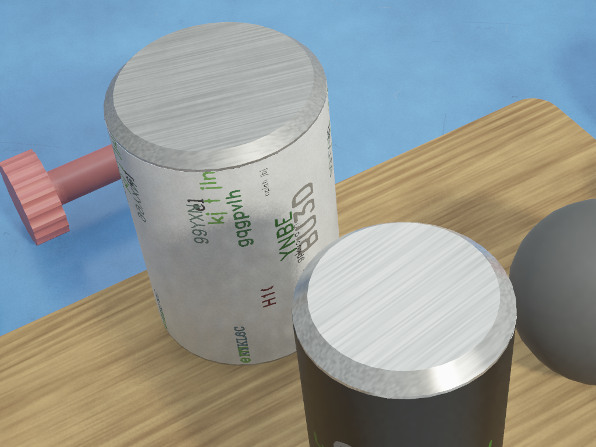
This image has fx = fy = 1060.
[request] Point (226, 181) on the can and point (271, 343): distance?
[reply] 8.5 cm
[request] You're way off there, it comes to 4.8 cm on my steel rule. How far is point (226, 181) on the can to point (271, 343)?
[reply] 4.8 cm
